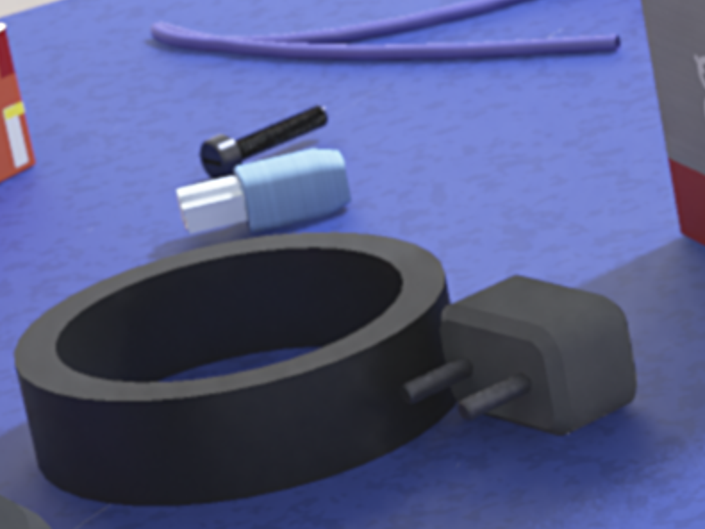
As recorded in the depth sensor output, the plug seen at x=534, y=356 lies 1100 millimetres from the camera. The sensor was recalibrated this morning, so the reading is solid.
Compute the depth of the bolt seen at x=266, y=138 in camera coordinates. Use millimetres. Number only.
1359
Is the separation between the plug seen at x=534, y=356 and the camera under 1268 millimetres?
yep
